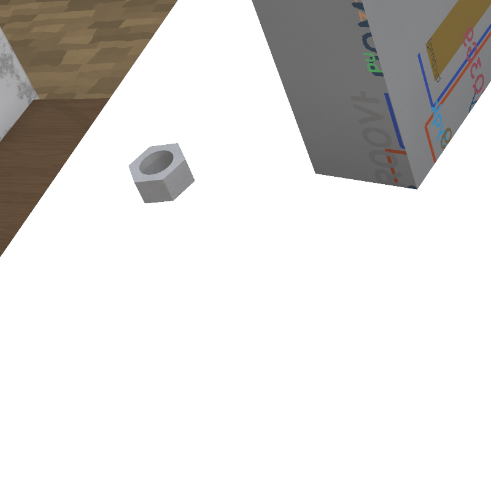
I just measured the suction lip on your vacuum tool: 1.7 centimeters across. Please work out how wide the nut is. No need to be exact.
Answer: 2 centimeters
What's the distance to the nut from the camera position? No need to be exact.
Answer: 37 centimeters
